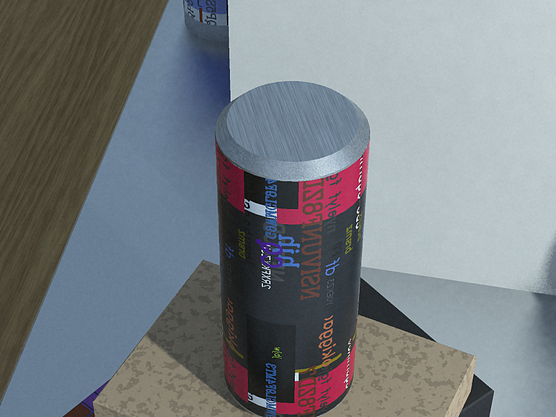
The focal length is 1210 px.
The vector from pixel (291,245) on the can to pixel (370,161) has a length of 32 cm.
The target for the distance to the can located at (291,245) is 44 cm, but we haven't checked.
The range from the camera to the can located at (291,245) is 41 cm.
